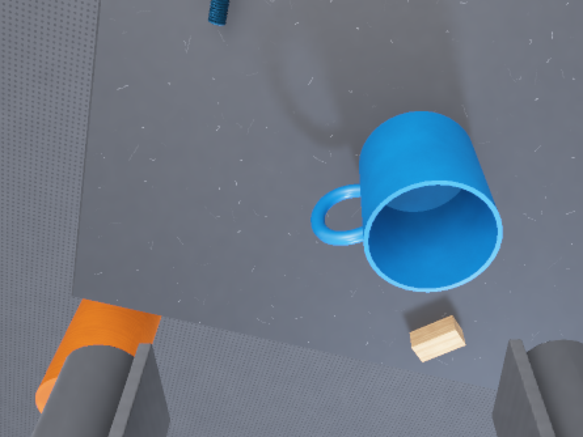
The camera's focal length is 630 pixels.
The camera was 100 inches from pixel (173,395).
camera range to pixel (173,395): 100 inches.
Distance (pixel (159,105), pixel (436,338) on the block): 15 inches.
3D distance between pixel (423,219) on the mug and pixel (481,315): 6.6 inches.
